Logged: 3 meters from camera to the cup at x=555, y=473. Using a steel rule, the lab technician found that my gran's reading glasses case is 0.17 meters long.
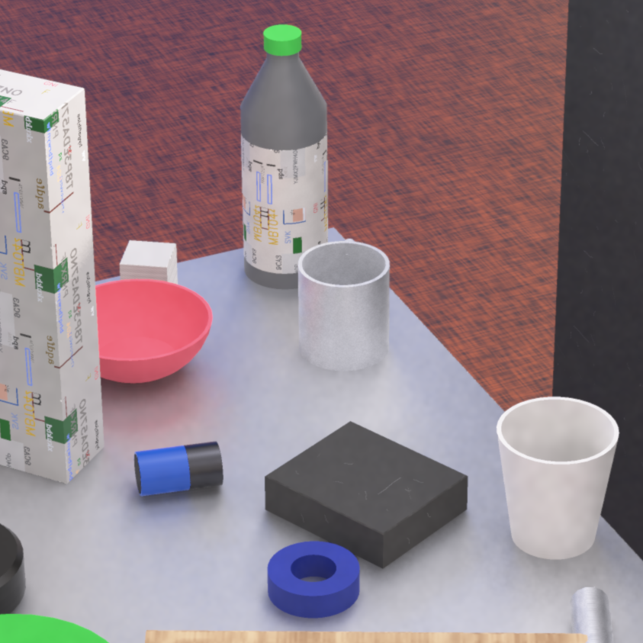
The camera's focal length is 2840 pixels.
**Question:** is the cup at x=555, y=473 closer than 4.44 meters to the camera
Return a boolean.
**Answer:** true

